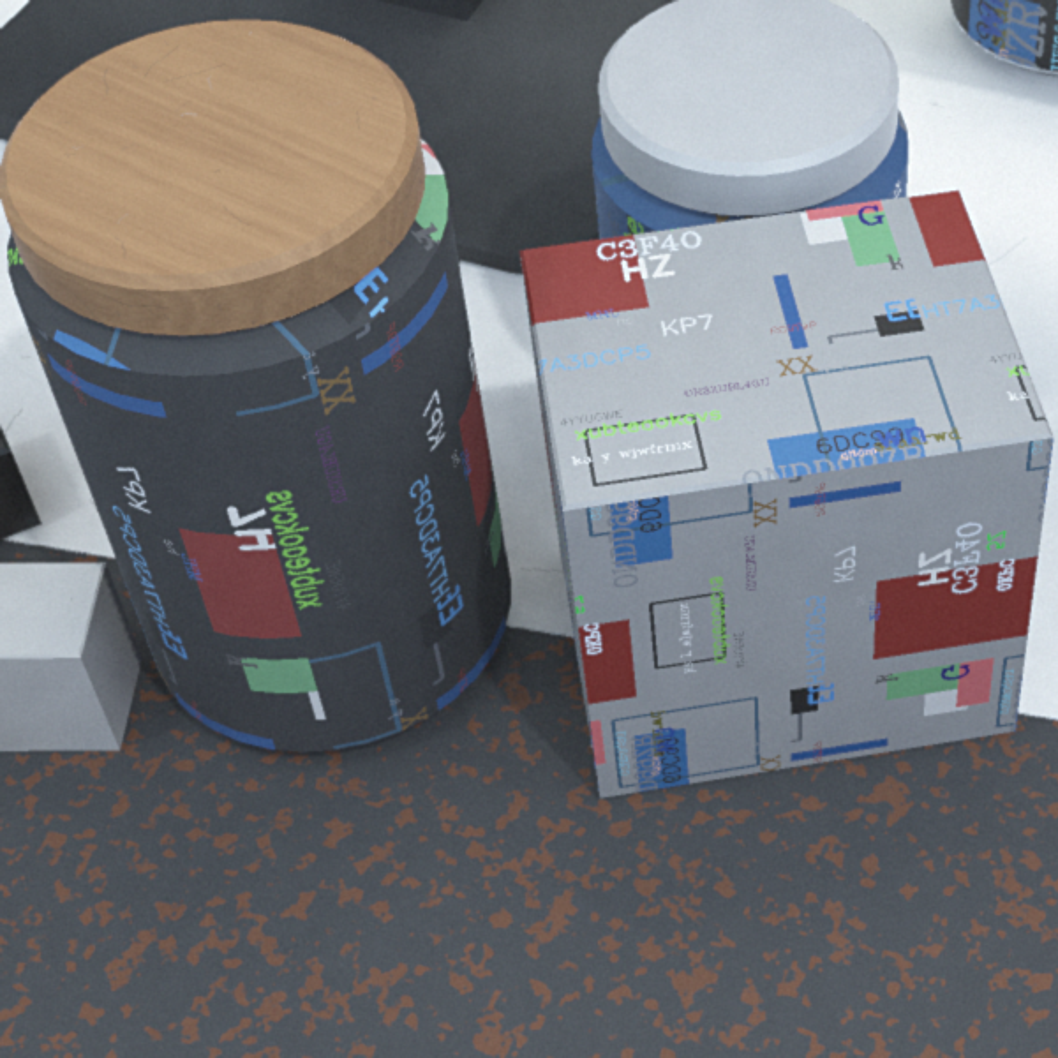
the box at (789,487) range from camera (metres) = 0.408
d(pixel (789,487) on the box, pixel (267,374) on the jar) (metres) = 0.1
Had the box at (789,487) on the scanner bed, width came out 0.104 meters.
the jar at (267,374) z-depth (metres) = 0.422
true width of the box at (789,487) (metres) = 0.104
